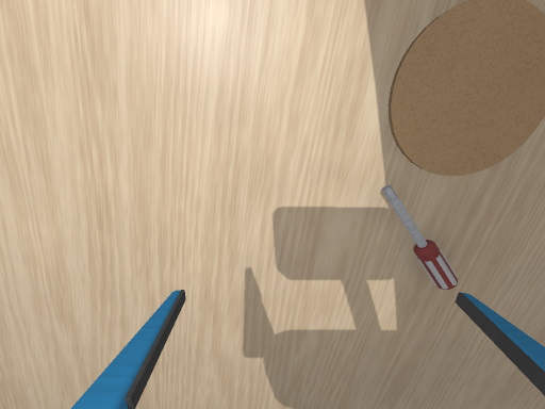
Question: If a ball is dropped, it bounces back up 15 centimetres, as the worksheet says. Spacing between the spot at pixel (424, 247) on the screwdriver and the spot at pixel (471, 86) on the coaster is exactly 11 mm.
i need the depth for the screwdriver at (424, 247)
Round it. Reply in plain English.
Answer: It's roughly 18 centimetres from the lens.

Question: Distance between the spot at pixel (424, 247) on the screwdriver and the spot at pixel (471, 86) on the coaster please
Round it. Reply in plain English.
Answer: It looks closer to 11 centimetres, so I'd double-check that 11 mm.

